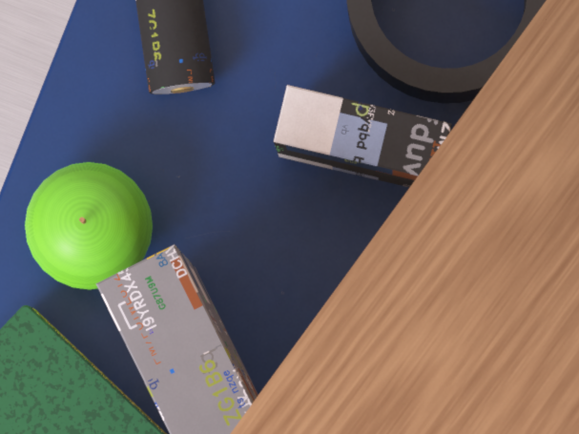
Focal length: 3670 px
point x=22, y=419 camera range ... 5.8 feet
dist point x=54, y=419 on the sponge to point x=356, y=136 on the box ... 0.7 feet
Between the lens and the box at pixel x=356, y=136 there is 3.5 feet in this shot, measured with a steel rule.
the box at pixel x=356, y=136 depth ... 3.5 feet
